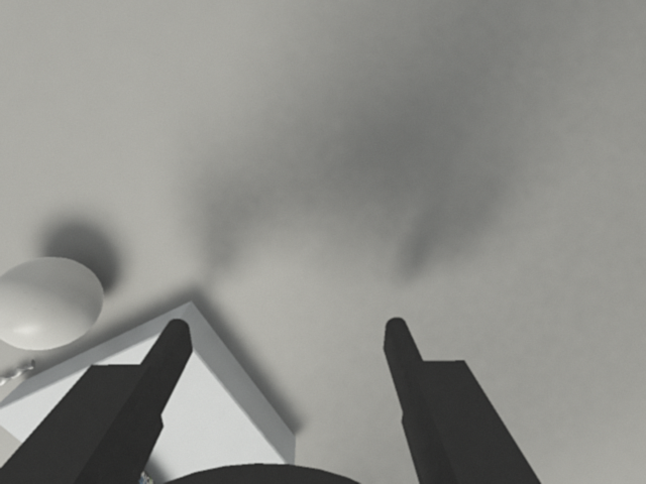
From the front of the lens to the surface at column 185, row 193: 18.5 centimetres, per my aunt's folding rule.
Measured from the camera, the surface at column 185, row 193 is 18.5 centimetres away.
